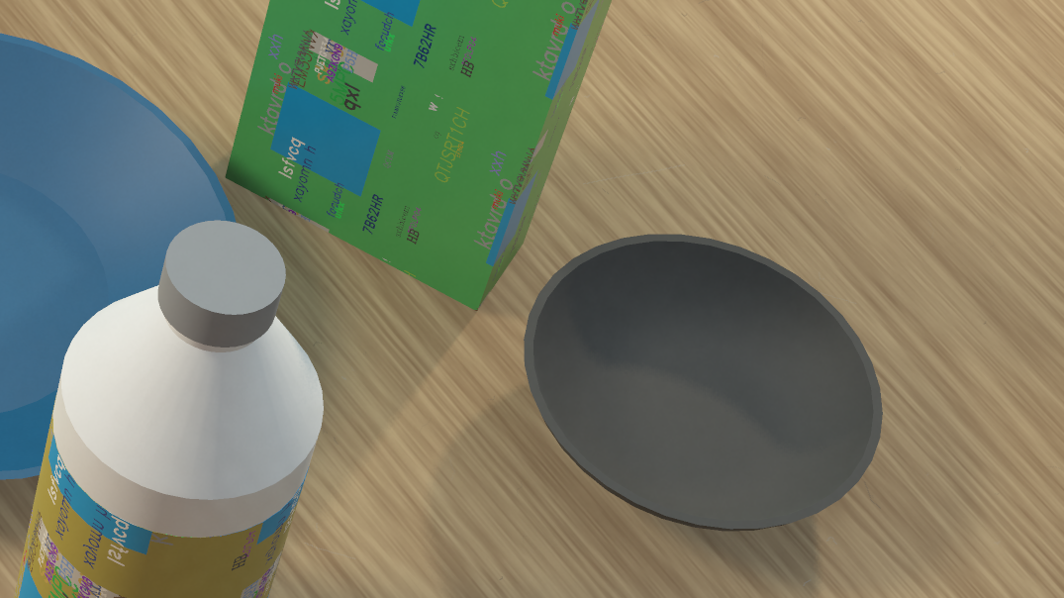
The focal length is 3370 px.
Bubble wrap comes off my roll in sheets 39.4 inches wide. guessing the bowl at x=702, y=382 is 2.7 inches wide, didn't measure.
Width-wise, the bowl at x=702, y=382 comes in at 4.5 inches.
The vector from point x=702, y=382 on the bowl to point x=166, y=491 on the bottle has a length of 10.3 inches.
